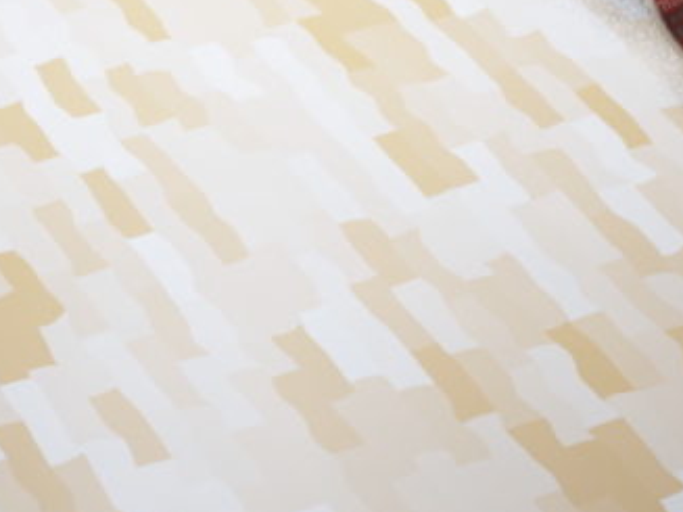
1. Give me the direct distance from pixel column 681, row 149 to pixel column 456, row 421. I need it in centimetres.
22.3cm
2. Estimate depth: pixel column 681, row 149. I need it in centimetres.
131.1cm
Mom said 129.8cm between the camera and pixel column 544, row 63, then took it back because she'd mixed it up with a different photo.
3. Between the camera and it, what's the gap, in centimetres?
135.8cm
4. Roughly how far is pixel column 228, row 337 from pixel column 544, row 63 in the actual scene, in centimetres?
25.8cm
